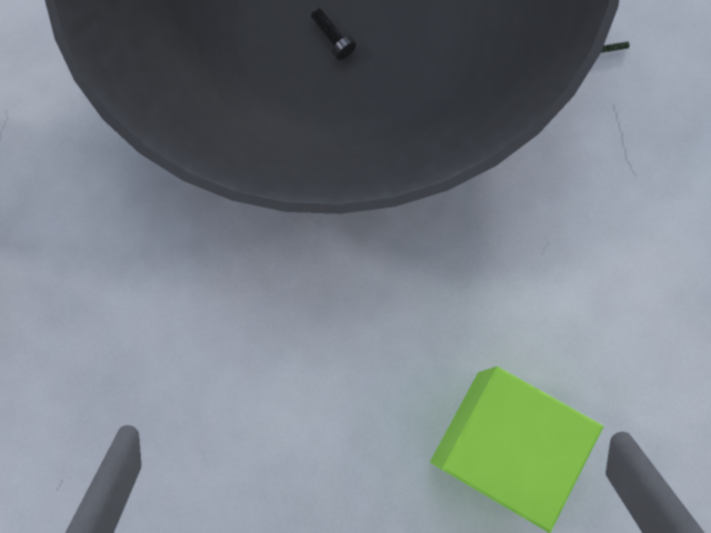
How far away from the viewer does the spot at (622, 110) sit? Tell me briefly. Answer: The spot at (622, 110) sits about 28.8 cm away.
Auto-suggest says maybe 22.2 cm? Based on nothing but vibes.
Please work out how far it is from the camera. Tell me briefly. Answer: Roughly 28.8 cm.
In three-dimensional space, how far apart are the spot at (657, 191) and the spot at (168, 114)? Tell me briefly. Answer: It's about 18.3 cm.
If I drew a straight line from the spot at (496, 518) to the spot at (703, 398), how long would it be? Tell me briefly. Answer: Close to 8.5 cm.
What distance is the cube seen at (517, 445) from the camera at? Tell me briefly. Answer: Its depth is about 22.7 cm.
